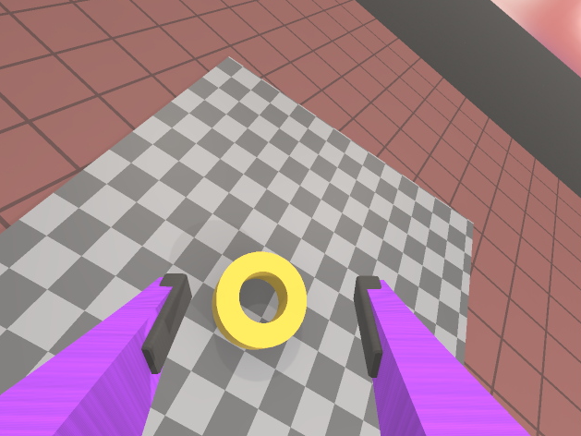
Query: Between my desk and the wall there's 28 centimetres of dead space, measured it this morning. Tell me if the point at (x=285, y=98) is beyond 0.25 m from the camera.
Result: Yes
